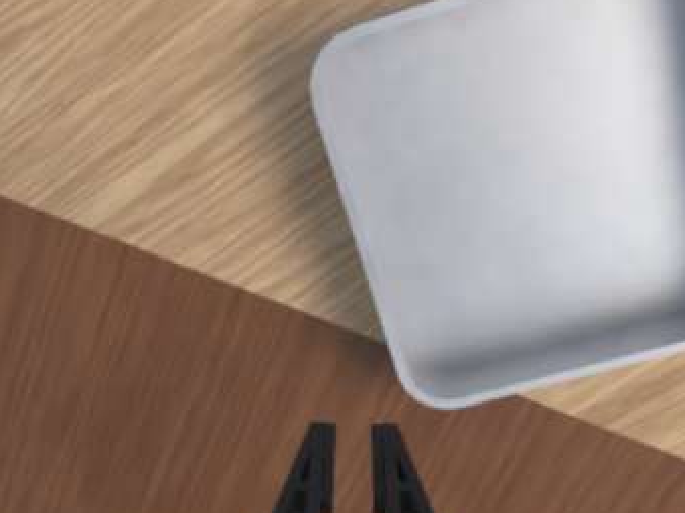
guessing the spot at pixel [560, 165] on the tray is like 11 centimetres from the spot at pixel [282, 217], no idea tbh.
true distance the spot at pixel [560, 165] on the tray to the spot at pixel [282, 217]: 9 centimetres
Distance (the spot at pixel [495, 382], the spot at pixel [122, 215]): 14 centimetres
